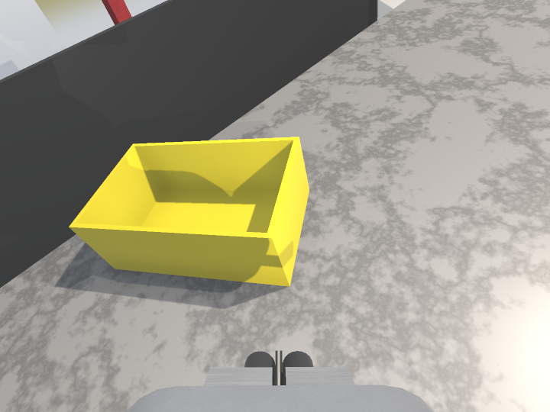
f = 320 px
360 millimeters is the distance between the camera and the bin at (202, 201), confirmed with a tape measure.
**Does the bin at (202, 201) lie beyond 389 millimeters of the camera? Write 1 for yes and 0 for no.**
0

